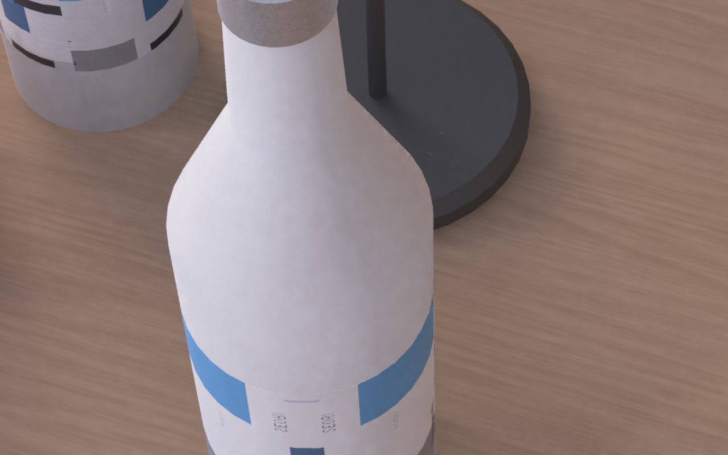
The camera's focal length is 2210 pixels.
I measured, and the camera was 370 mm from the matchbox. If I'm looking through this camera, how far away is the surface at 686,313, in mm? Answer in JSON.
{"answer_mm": 822}
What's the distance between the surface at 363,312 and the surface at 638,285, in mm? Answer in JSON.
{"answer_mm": 244}
